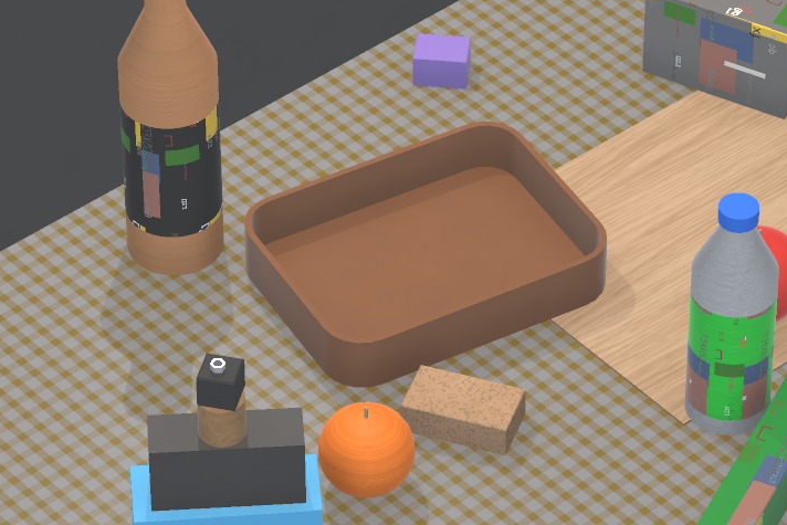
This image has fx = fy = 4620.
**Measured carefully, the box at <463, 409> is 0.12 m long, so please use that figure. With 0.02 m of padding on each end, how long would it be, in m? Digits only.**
0.16

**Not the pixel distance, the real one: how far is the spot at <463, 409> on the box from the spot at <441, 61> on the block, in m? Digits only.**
0.56

